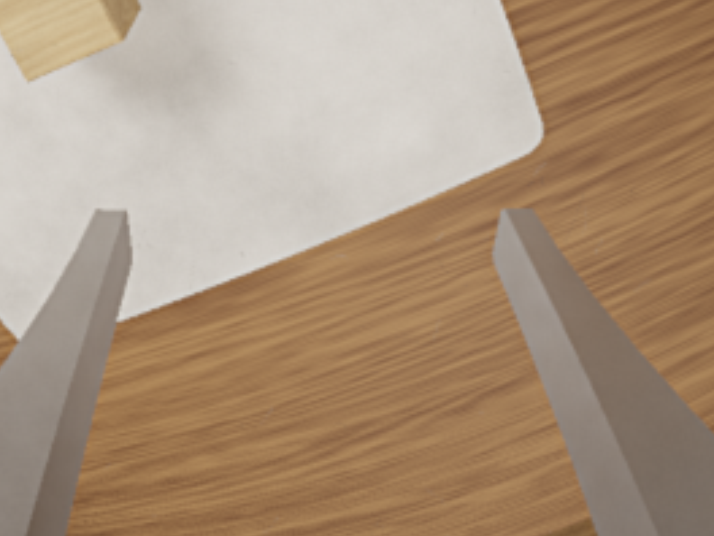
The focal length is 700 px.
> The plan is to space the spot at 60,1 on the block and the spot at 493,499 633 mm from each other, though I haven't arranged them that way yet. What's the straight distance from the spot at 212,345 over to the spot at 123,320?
approx. 44 mm
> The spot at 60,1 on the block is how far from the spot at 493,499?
approx. 402 mm
